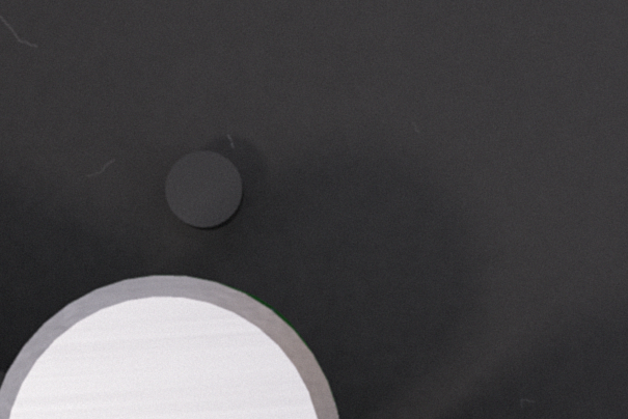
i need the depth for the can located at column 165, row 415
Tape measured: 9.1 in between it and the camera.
9.1 in
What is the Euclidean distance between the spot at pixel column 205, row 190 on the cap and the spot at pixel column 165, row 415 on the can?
4 in
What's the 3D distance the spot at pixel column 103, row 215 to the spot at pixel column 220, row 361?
4.6 in
